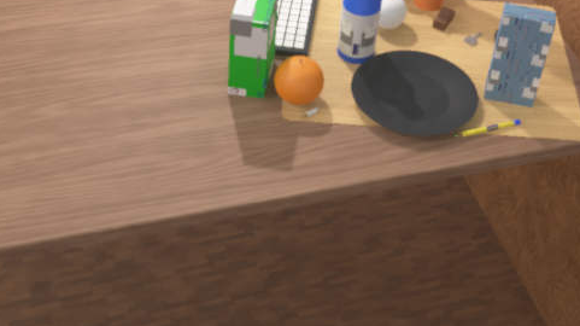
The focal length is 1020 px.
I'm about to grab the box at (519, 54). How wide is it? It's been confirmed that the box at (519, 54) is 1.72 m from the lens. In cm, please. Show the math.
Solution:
Depth ~ 172.0 cm, as given
Opposite edges: (493, 49), (544, 61)
Size in pixels = sqrt((544 - 493)**2 + (61 - 49)**2) = 52 px
Real size = depth * size in pixels / focal length = 172.0 * 52 / 1020 = 8.8 cm
